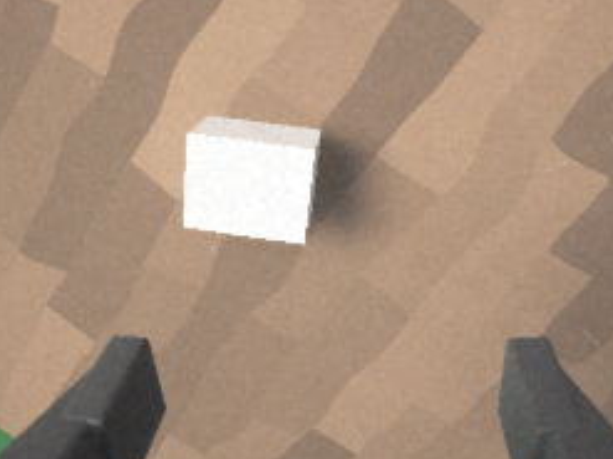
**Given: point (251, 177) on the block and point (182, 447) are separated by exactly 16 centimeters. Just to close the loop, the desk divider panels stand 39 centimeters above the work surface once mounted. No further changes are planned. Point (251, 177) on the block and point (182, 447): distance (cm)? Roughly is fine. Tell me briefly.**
Straight-line distance, point (251, 177) on the block to point (182, 447): 16 centimeters.

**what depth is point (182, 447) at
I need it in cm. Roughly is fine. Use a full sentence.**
The camera depth at point (182, 447) is 28 centimeters.

